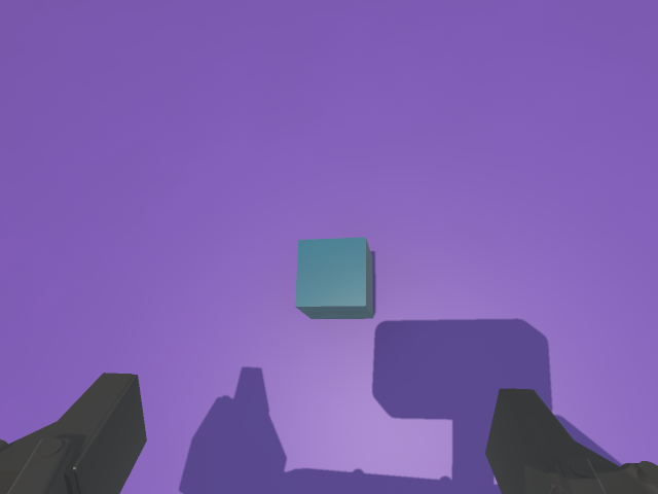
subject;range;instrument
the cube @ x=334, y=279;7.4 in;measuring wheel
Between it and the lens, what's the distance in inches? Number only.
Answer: 7.4
